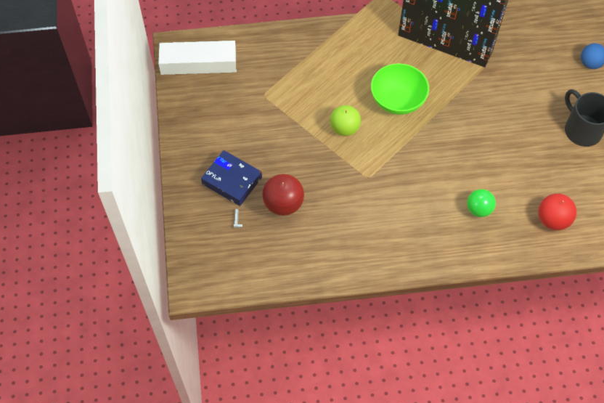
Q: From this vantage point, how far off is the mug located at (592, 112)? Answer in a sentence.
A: That's 6.4 feet.
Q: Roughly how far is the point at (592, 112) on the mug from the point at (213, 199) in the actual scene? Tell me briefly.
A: Estimated: 2.7 feet.
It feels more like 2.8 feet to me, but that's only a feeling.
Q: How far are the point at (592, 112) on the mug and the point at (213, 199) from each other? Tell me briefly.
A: About 2.7 feet.
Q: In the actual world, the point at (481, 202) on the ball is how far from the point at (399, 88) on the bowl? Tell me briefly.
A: 1.1 feet or so.
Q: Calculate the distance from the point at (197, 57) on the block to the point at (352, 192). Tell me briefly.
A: Estimated: 1.5 feet.
